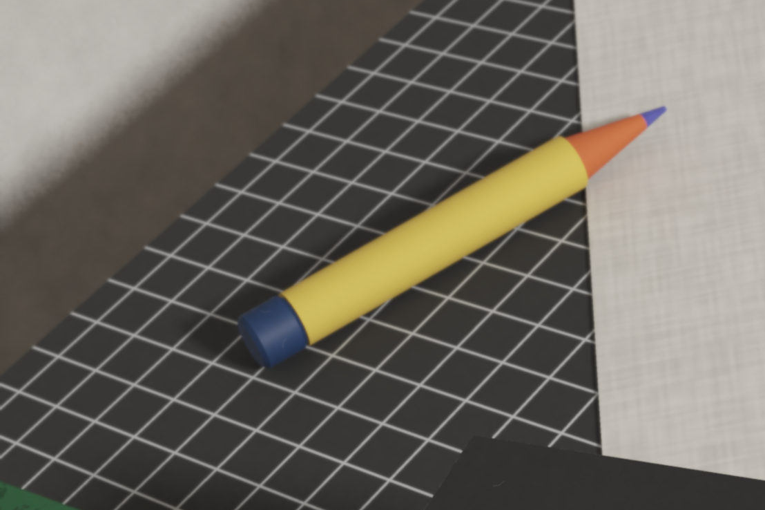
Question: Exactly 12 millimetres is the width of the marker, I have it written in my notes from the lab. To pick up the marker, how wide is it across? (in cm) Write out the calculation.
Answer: Real span ≈ 1.2 cm (your figure)
There's nothing to calculate: the width is 1.2 cm.
